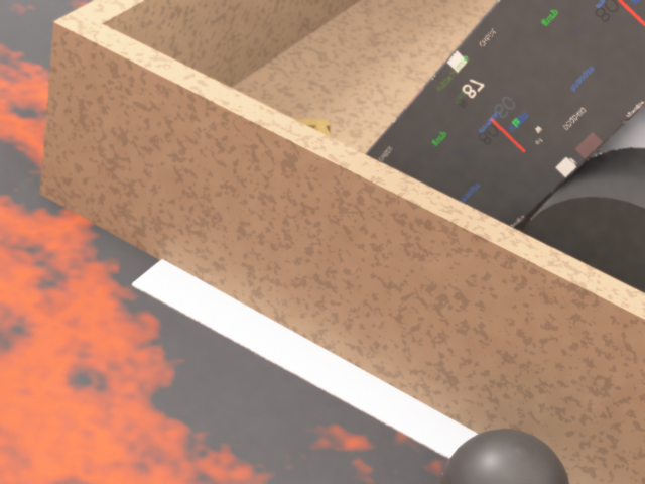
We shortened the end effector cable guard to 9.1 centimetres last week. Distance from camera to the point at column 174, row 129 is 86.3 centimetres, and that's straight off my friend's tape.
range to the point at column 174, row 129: 86.3 centimetres
